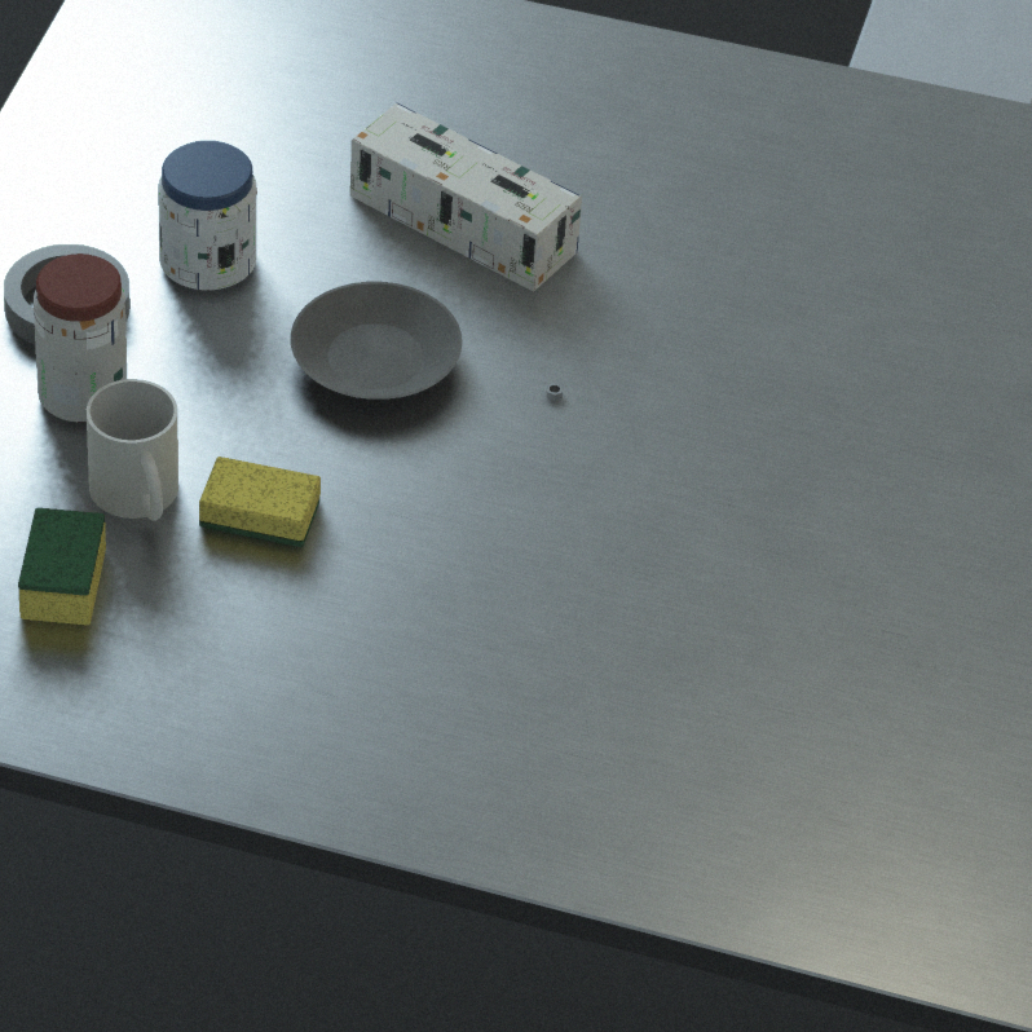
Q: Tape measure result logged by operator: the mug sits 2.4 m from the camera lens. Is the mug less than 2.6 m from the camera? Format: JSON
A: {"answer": true}
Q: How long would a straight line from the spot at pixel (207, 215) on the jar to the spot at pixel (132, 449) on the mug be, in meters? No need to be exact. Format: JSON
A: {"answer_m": 0.2}
